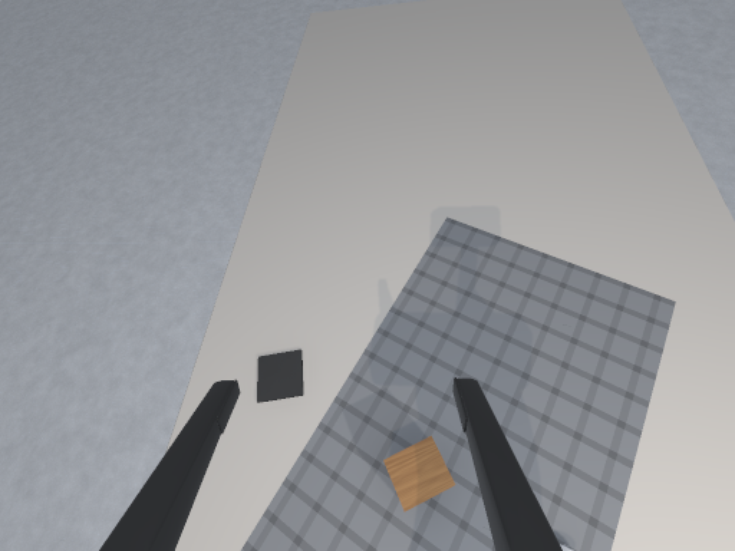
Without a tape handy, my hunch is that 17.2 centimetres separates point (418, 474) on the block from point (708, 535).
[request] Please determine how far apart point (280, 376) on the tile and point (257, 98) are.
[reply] 228.8 centimetres
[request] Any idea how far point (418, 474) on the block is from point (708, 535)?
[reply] 23.9 centimetres
